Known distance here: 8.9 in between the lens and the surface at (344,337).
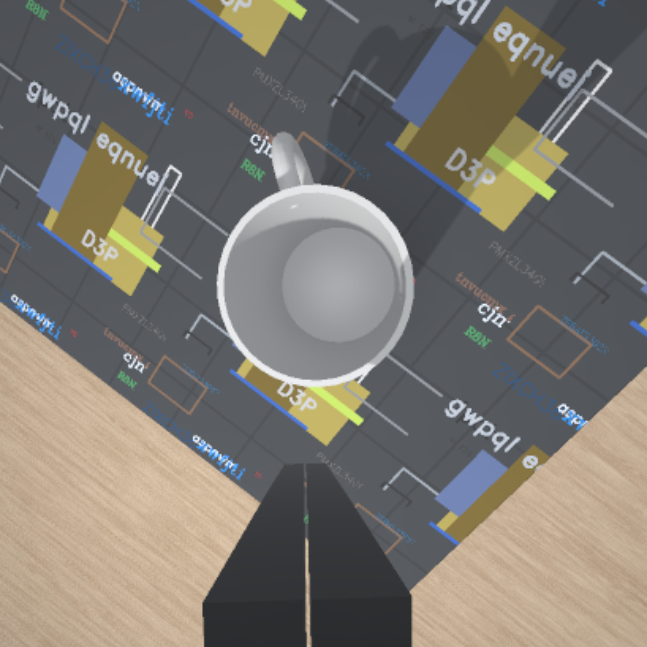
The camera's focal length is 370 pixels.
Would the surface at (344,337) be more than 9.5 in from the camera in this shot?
no

